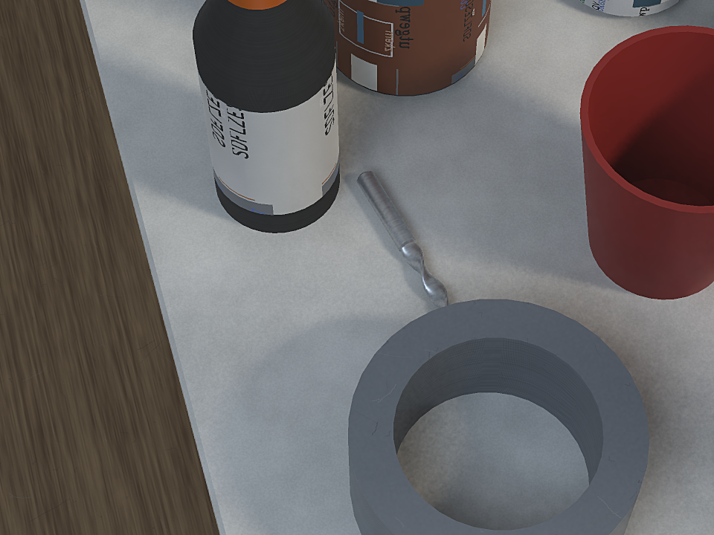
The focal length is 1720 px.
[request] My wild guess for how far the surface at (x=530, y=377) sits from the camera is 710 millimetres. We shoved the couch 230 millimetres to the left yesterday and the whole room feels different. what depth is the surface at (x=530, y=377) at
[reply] I'd estimate 663 millimetres.
